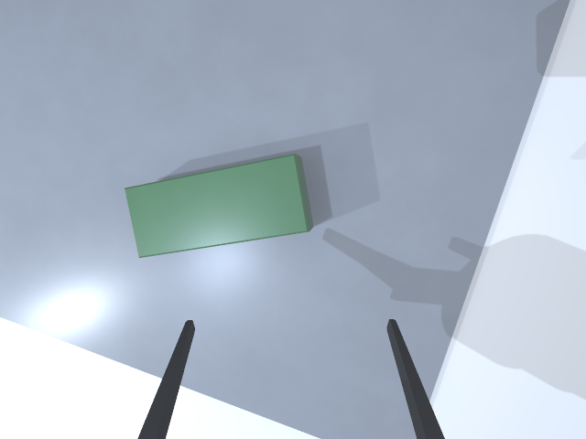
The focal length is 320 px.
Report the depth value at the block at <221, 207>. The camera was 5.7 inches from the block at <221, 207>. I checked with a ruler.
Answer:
5.7 inches
